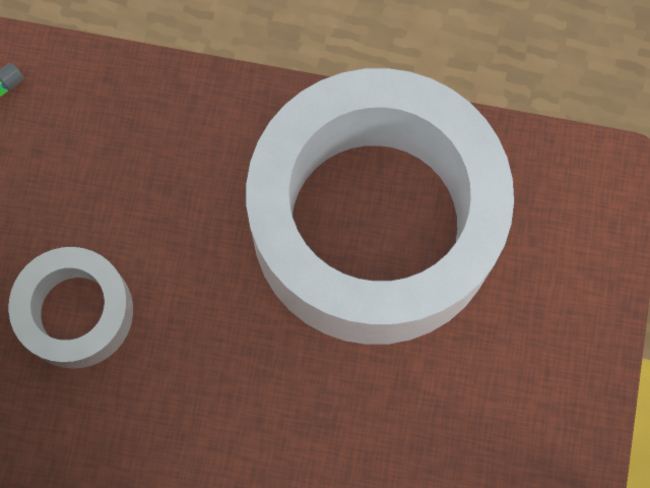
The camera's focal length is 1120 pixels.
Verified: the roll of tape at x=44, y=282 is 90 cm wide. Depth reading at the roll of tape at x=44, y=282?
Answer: 49.2 cm
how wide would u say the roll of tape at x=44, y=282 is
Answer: I think there's been a mix-up: it looks like 5 cm, not 90 cm.
